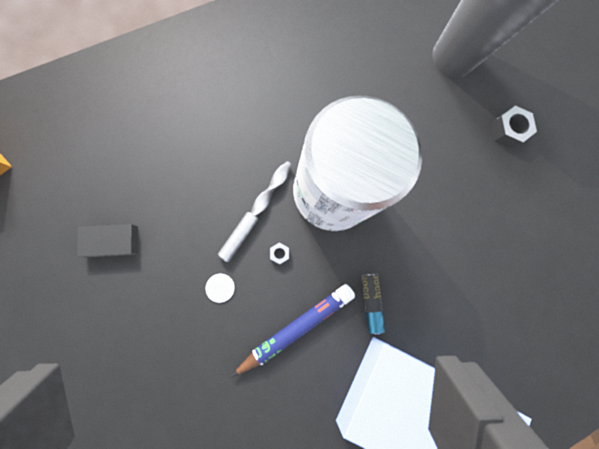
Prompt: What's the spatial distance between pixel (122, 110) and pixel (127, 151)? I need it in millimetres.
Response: 40 millimeters

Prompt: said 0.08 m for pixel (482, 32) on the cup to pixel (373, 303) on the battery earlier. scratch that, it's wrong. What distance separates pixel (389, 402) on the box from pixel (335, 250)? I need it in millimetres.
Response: 128 millimeters

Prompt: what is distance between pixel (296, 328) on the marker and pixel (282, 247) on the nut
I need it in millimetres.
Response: 70 millimeters

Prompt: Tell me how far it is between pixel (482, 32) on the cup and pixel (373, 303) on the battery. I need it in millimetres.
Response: 243 millimeters

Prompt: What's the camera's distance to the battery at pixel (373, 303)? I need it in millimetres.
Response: 281 millimeters

